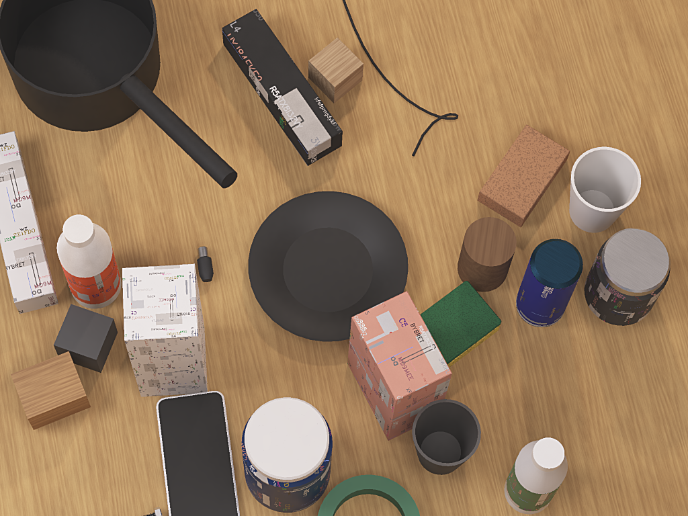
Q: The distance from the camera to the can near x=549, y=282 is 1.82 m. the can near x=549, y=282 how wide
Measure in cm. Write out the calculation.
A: Distance from the camera = 182.0 cm, as given
Endpoints: (525, 272), (572, 293)
Apparent size = √((572 − 525)² + (293 − 272)²) = 51 px
Focal length ≈ 1810 px
Real size = distance from the camera × apparent size ÷ focal length = 182.0 × 51 ÷ 1810 = 5.1 cm
